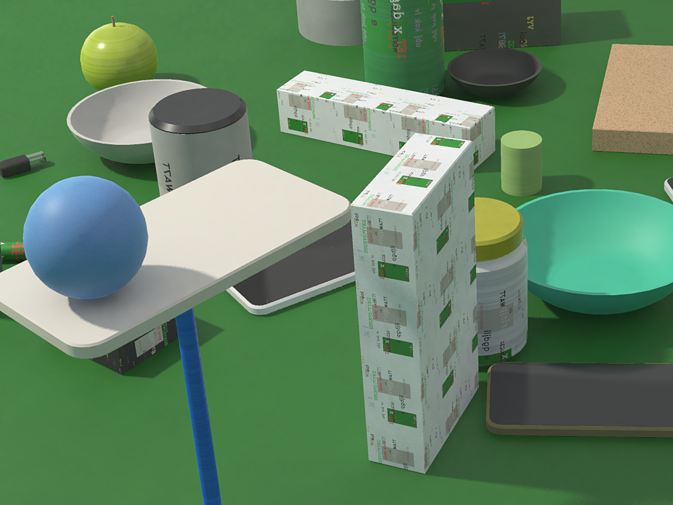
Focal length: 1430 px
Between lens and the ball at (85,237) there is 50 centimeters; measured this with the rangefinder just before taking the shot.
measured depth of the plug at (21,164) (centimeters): 97.8
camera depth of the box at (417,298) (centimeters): 63
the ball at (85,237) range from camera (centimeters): 50
